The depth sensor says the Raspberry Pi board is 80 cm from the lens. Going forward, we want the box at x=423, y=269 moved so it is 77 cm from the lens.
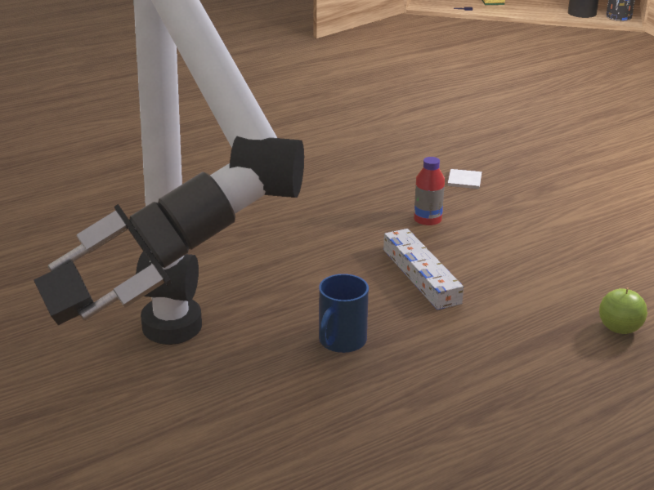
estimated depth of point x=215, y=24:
288 cm
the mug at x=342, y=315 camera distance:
151 cm
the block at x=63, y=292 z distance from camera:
114 cm
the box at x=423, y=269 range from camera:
168 cm
